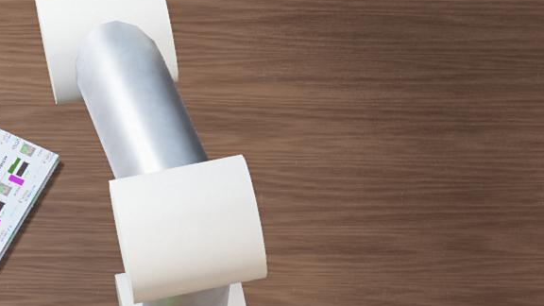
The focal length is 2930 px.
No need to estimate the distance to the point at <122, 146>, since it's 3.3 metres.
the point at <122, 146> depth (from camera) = 3.3 metres
